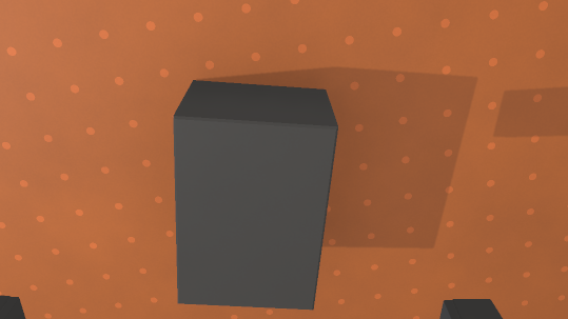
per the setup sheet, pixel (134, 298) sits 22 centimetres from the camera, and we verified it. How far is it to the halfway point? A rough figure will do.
11 centimetres.
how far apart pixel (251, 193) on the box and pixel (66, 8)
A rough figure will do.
9 centimetres.
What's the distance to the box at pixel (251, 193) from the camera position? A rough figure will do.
15 centimetres.
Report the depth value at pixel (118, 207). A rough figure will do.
20 centimetres.
